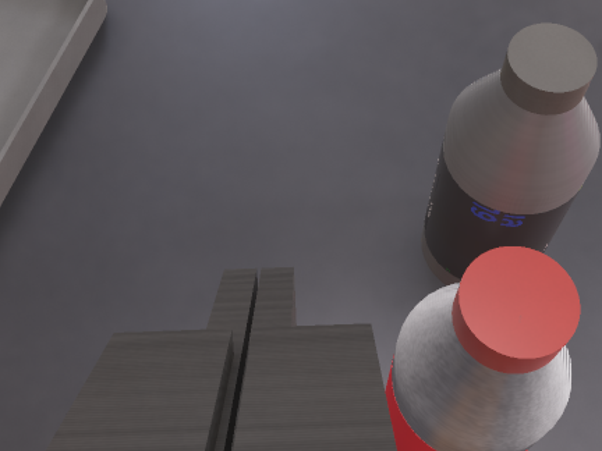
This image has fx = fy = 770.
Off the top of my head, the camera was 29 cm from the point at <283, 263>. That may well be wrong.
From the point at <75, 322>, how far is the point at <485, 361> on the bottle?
24 cm
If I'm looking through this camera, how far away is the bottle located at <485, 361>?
19.6 cm
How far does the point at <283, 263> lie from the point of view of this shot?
38.8 cm
